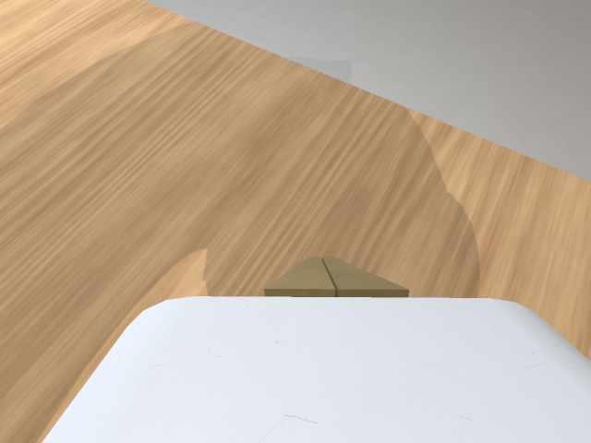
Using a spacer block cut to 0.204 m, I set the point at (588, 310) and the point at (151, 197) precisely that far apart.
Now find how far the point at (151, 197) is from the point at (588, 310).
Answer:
0.204 m.
